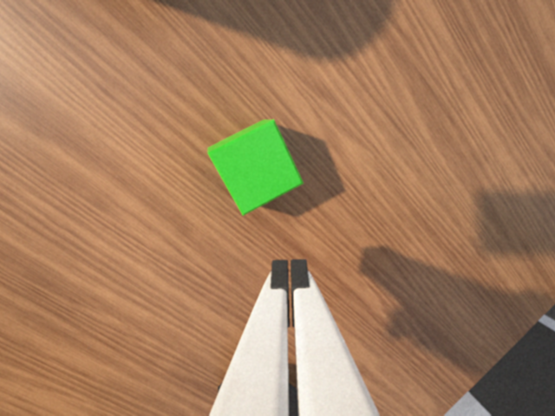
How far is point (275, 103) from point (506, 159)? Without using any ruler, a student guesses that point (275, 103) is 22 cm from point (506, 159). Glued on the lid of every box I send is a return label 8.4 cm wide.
Around 16.9 cm

